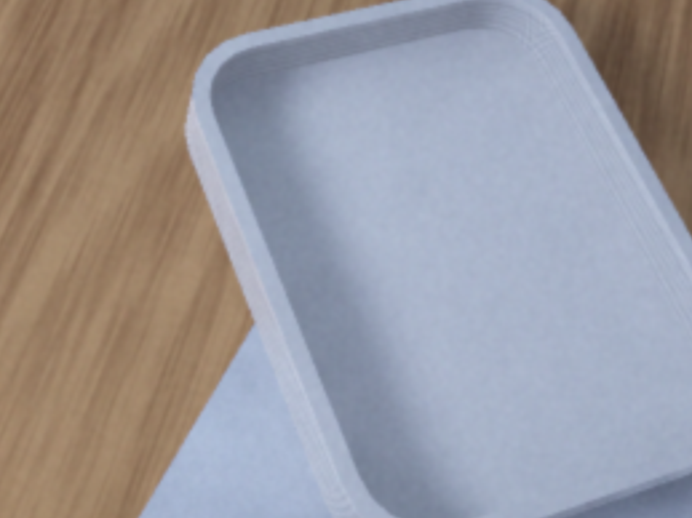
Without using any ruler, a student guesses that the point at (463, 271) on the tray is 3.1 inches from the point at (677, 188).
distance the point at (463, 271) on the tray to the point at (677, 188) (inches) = 4.2
